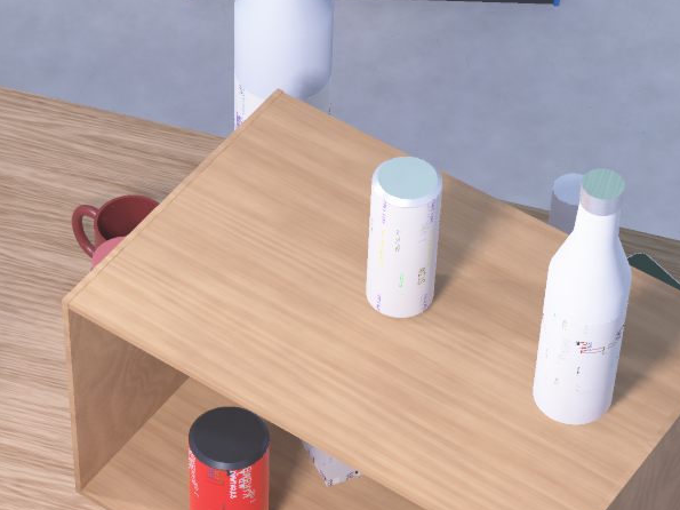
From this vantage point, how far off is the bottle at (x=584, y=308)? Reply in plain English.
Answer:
The range from the camera to the bottle at (x=584, y=308) is 1.92 m.
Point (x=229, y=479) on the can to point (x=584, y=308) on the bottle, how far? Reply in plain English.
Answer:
As the crow flies, point (x=229, y=479) on the can to point (x=584, y=308) on the bottle is 0.38 m.
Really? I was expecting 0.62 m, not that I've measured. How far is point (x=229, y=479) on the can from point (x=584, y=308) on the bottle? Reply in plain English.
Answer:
Going straight from point (x=229, y=479) on the can to point (x=584, y=308) on the bottle covers 0.38 m.
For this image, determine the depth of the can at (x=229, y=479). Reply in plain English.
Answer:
The camera depth at the can at (x=229, y=479) is 2.15 m.
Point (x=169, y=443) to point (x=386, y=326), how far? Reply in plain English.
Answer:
Measured in 3D, the distance from point (x=169, y=443) to point (x=386, y=326) is 0.31 m.
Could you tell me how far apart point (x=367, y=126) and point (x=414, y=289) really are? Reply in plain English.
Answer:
The 3D distance between point (x=367, y=126) and point (x=414, y=289) comes to 1.58 m.
